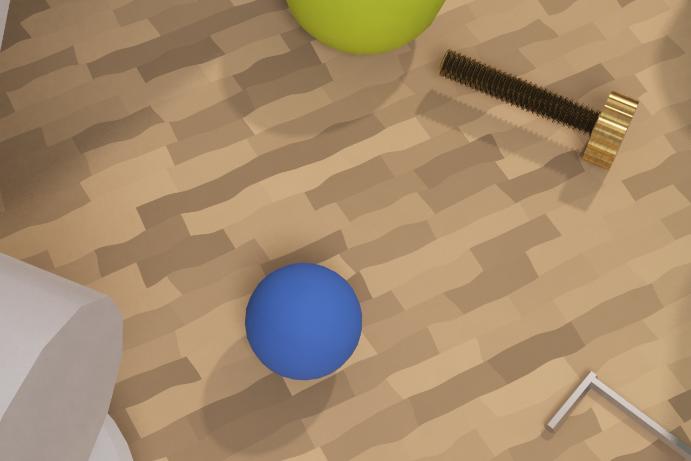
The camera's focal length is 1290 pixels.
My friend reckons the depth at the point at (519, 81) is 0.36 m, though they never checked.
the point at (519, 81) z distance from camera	0.496 m
